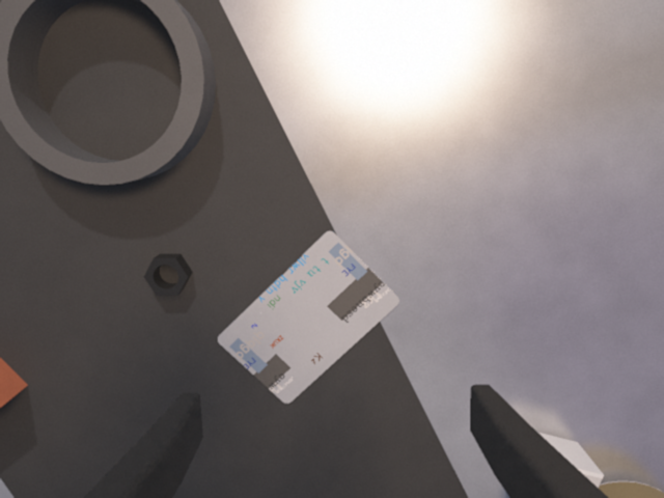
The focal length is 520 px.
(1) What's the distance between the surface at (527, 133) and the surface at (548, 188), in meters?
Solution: 0.03 meters.
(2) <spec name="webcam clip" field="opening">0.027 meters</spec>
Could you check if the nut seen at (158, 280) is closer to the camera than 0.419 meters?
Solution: Yes.
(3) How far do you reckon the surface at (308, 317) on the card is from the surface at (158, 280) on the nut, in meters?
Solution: 0.08 meters.
